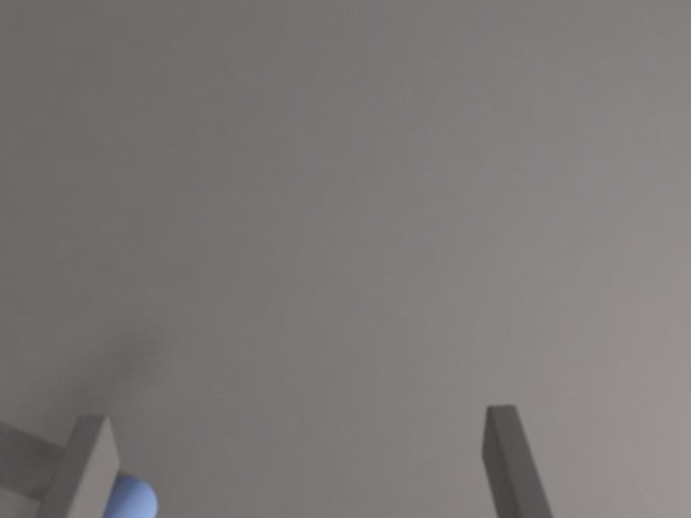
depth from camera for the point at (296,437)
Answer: 0.385 m
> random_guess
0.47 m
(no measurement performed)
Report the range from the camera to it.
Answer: 0.385 m
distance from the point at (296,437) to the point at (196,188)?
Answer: 0.145 m
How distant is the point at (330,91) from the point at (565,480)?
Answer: 0.247 m
